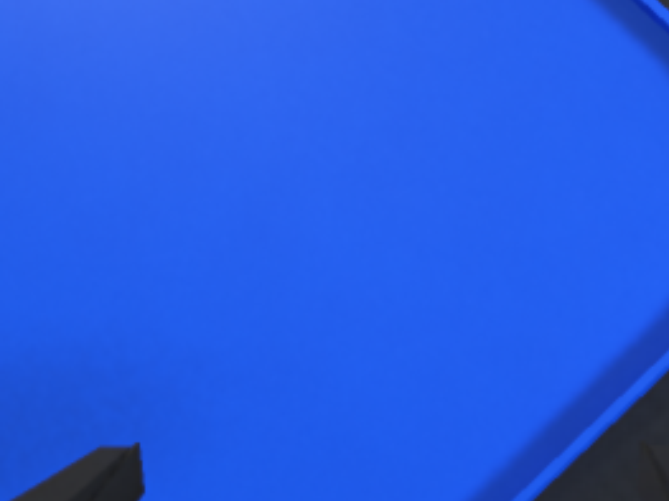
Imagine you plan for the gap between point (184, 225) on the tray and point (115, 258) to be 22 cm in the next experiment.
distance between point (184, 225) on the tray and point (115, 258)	2.1 cm.
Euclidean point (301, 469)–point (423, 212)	6.8 cm.
